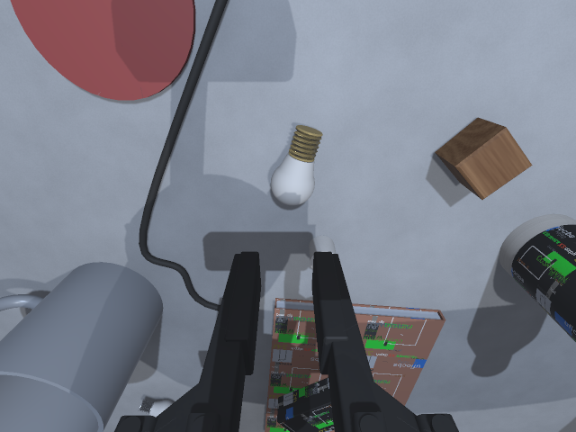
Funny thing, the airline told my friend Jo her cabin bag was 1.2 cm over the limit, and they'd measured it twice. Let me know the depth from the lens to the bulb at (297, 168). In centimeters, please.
17
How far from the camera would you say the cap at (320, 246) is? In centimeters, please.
21
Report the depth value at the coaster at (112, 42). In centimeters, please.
16
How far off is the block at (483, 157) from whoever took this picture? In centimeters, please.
16
